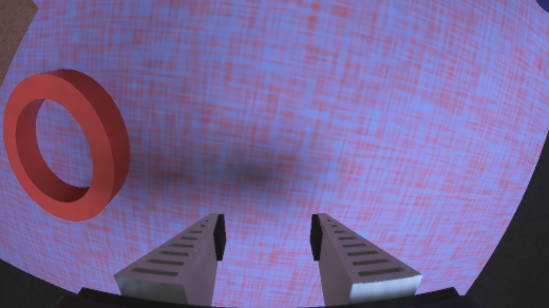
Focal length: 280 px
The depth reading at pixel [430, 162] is 183 millimetres.
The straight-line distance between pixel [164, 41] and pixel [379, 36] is 128 millimetres.
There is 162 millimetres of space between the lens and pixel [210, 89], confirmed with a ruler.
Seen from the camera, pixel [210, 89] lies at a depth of 162 millimetres.
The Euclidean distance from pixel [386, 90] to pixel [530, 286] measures 2864 millimetres.
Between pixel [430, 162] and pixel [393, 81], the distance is 67 millimetres.
